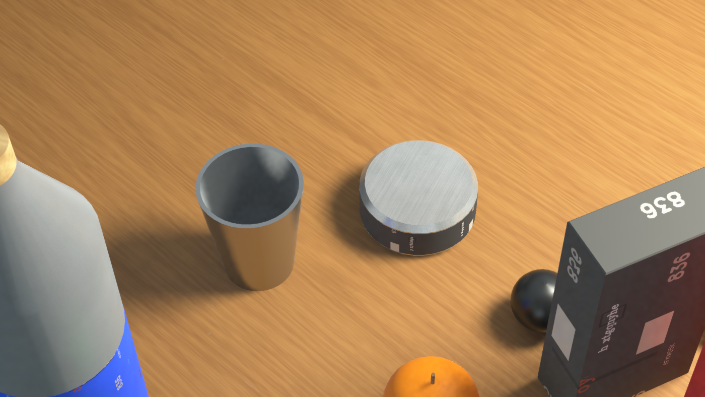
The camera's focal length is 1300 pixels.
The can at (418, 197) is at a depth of 92 centimeters.
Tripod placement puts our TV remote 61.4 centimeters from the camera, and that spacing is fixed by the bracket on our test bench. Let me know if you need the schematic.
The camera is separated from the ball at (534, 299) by 86.2 centimeters.
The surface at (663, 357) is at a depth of 83.1 centimeters.
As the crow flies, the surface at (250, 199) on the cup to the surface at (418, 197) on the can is 11.8 centimeters.
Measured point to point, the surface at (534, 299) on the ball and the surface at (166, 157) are 30.8 centimeters apart.
